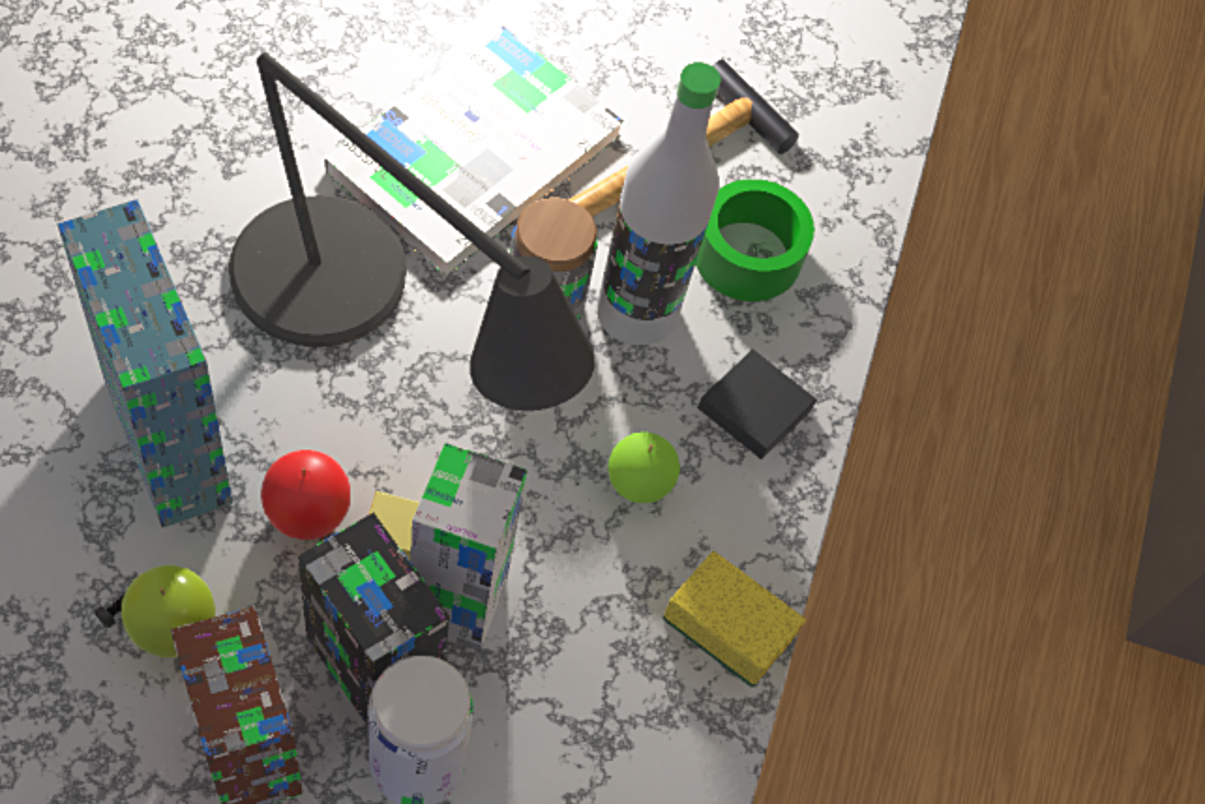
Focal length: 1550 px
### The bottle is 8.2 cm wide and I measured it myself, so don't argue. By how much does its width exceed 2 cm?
6.2 cm.

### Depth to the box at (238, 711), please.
About 124 cm.

